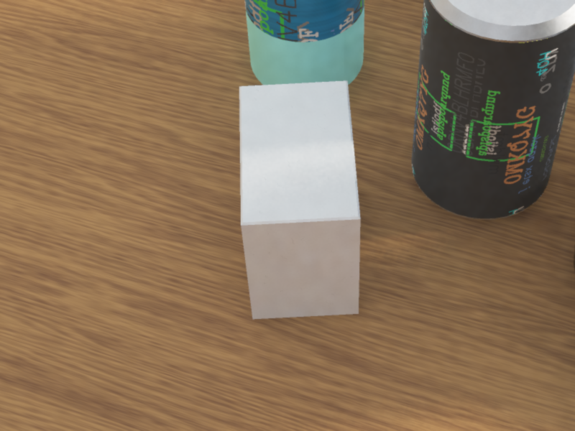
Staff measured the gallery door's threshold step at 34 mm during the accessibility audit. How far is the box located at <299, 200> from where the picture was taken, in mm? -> 437 mm
